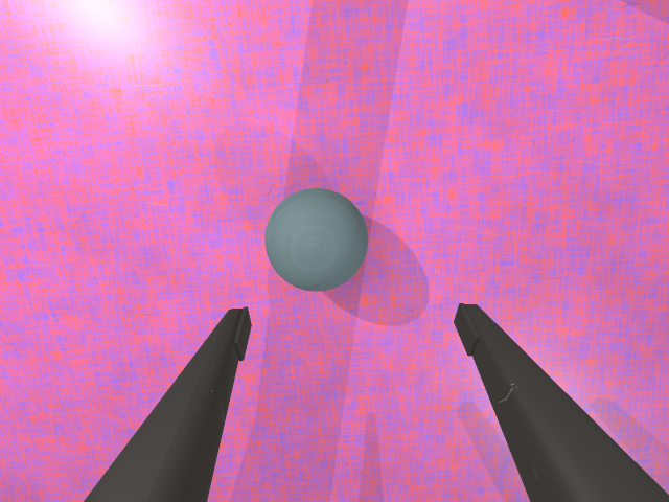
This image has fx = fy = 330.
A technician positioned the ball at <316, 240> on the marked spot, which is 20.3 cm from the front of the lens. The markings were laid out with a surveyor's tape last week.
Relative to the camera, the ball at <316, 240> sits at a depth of 20.3 cm.
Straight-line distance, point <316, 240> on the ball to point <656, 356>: 33.8 cm.
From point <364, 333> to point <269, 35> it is 25.3 cm.
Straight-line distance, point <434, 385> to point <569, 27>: 31 cm.
